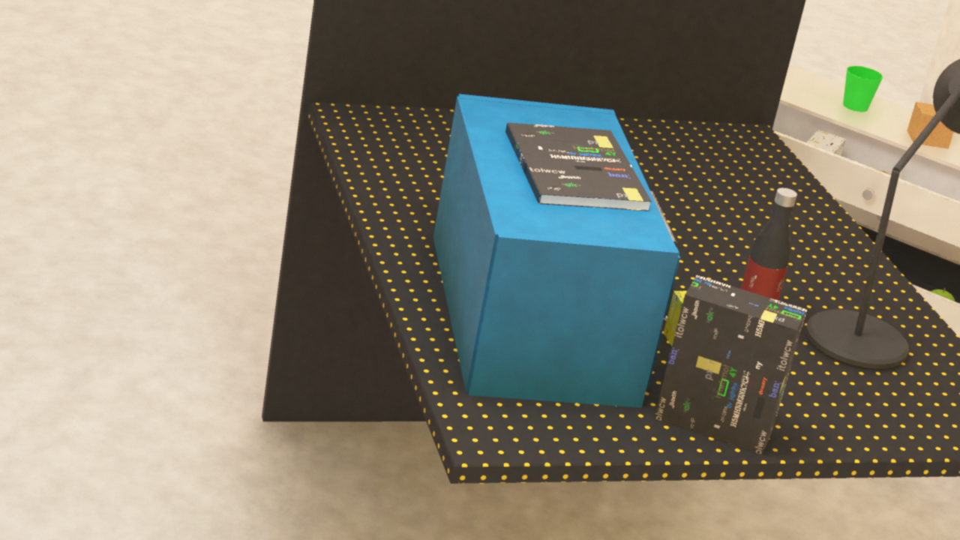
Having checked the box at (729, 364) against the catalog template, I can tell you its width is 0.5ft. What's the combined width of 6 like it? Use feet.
It works out to 3ft.
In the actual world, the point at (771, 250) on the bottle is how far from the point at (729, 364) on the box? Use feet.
1.1ft
